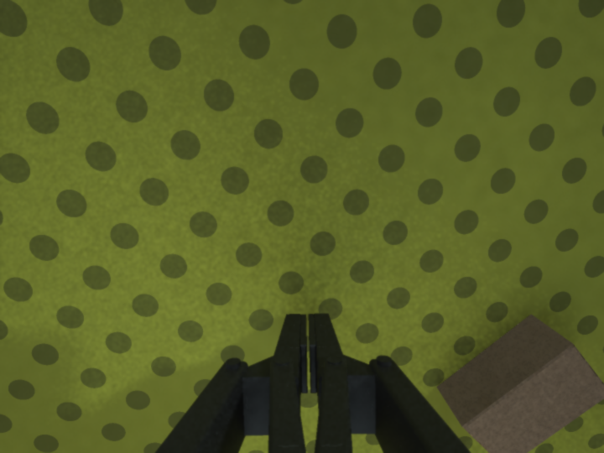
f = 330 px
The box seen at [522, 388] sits 0.15 metres from the camera.
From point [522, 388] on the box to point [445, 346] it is 0.036 metres.
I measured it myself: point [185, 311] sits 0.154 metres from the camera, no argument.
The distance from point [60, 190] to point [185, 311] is 0.073 metres.
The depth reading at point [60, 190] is 0.134 metres.
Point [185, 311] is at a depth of 0.154 metres.
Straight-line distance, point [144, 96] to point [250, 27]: 0.049 metres.
